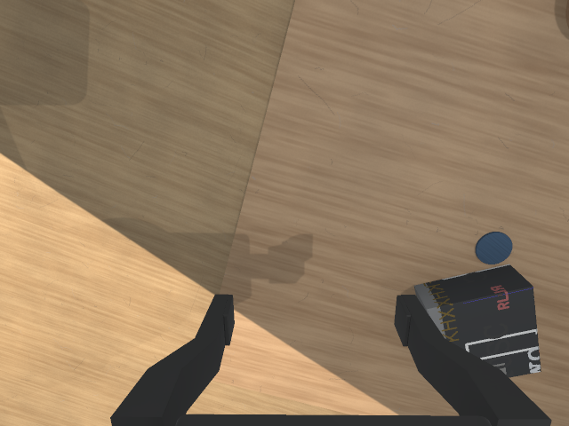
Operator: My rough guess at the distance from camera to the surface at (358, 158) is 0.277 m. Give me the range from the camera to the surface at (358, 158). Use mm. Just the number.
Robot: 252
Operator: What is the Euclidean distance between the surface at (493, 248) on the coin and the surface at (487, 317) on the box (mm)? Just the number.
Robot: 47
